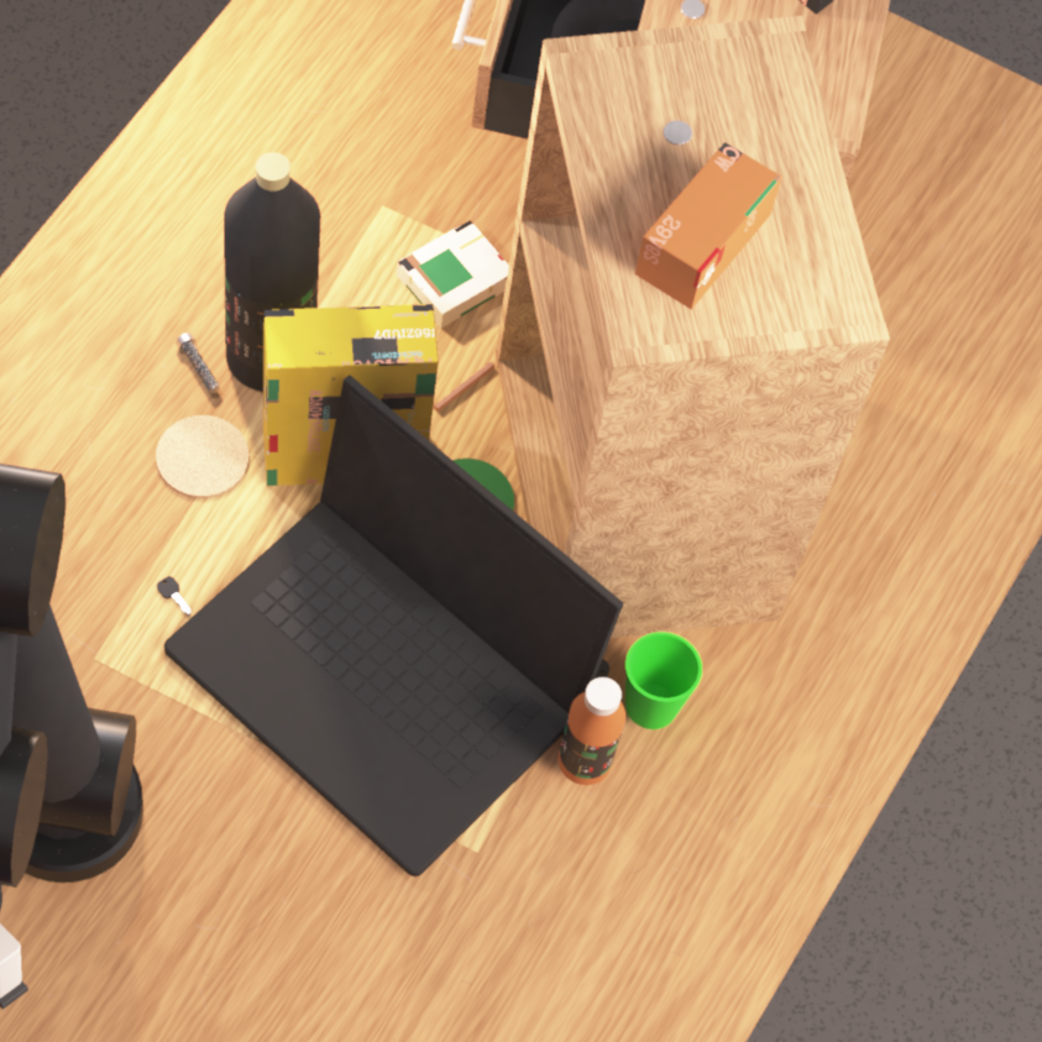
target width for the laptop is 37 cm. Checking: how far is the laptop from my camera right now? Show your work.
Physical size ~ 31.9 cm
Edge pixels: (278, 540), (538, 757)
Apparent size = sqrt((538 - 278)**2 + (757 - 540)**2) = 339 px
Focal length ~ 2670 px
Depth = focal length * physical size / apparent size = 2670 * 31.9 / 339 = 251.2 cm
